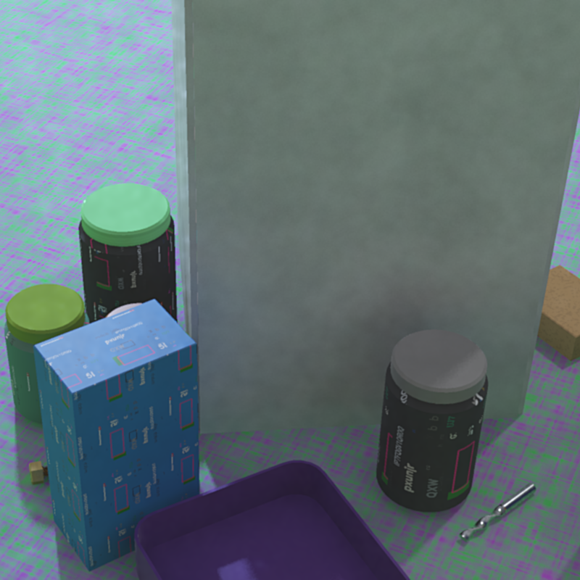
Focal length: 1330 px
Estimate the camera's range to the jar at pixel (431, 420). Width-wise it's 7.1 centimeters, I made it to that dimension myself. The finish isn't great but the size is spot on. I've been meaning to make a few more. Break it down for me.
Real size = 7.1 cm (as stated)
Edge pixels: (382, 414), (480, 427)
Size in pixels = √((480 - 382)² + (427 - 414)²) = 99 px
Distance = focal length × real size / size in pixels = 1330 × 7.1 / 99 = 95.4 cm
